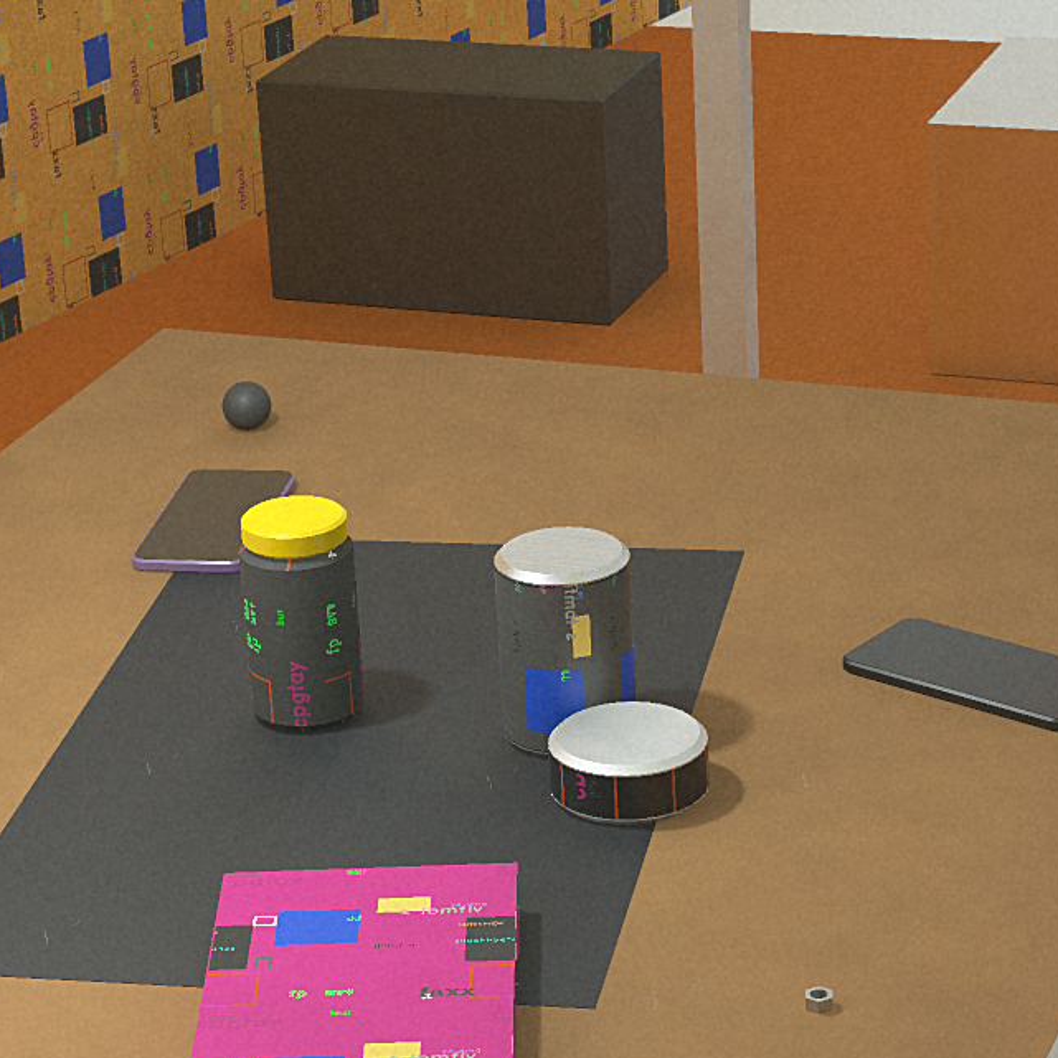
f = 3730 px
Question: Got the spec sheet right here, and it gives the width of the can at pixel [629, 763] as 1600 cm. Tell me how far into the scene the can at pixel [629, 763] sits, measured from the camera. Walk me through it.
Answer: 1600 cm can't be right, so I'll go by the picture.
Actual size ≈ 8.3 cm
Edge pixels: (550, 767), (707, 759)
Size in the image = sqrt((707 - 550)^2 + (767 - 759)^2) = 157 px
Distance = focal length * actual size / size in the image = 3730 * 8.3 / 157 = 197.2 cm
